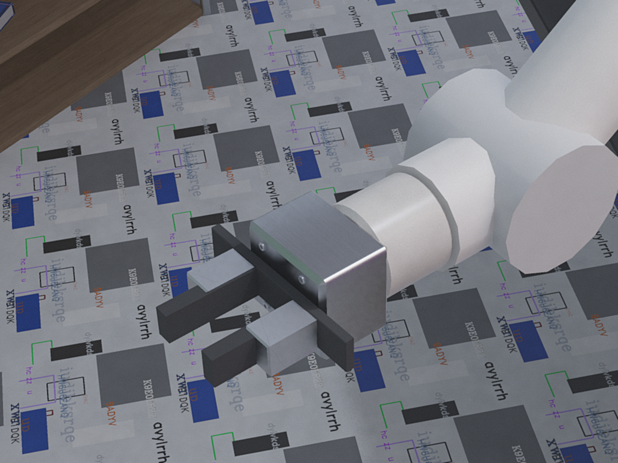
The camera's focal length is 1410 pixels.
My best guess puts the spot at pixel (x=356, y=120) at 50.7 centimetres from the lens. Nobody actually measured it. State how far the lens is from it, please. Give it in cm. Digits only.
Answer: 245.2
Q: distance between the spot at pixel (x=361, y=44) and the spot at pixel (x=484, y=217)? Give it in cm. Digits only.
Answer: 187.7
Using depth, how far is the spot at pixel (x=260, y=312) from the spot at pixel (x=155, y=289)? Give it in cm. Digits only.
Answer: 17.4
